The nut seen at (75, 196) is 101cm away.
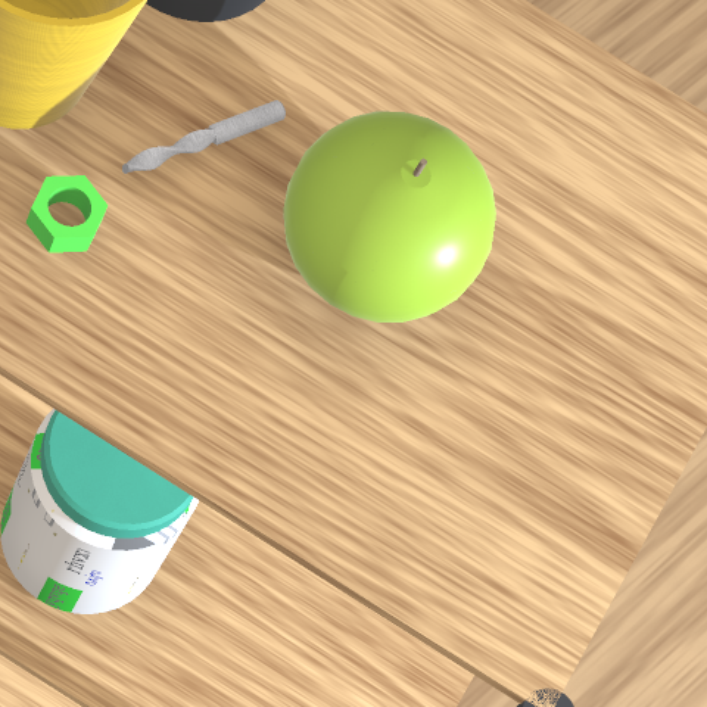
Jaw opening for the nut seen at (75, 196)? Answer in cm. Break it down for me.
Distance from the camera: about 101.0 cm (your figure)
Edge pixels: (36, 199), (96, 228)
Span in the image = sqrt((96 - 36)^2 + (228 - 199)^2) = 67 px
Focal length: about 2890 px
True span = distance from the camera * span in the image / focal length = 101.0 * 67 / 2890 = 2.3 cm
